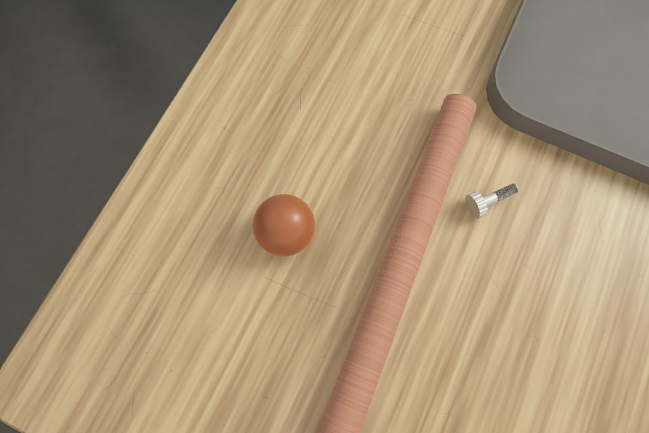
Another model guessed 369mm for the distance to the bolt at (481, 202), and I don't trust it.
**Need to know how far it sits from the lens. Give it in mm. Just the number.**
339

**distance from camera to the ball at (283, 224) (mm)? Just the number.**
310

